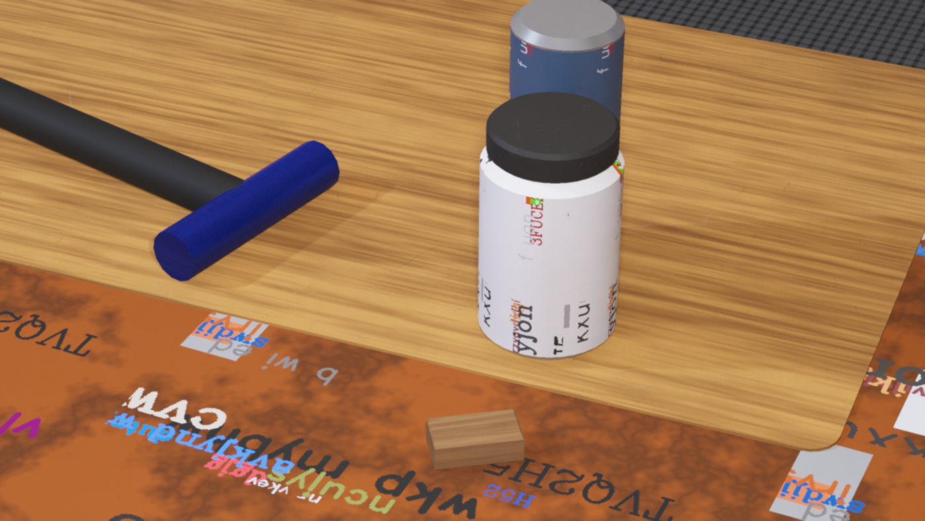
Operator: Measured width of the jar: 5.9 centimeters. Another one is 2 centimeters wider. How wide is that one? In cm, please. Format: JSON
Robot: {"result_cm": 7.9}
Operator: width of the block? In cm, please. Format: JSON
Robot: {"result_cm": 2.2}
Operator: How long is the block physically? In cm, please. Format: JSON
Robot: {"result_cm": 3.8}
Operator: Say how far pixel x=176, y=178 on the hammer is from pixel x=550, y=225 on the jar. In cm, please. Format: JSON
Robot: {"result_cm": 21.4}
